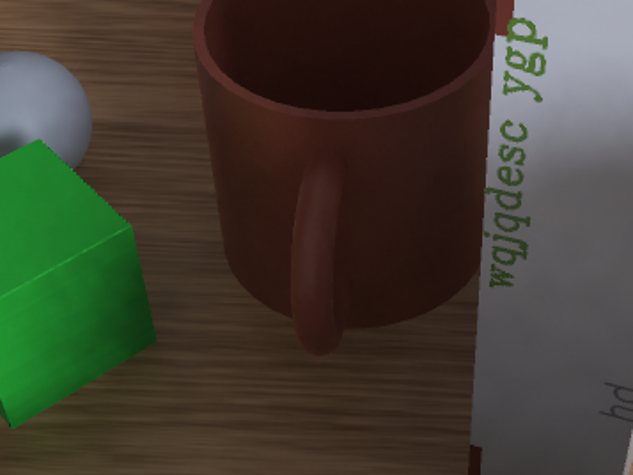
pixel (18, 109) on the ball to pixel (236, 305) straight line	8.6 cm
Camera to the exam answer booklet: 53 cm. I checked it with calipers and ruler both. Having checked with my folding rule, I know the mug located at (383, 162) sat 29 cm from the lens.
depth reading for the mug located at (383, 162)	29 cm
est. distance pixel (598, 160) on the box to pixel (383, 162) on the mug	9.6 cm
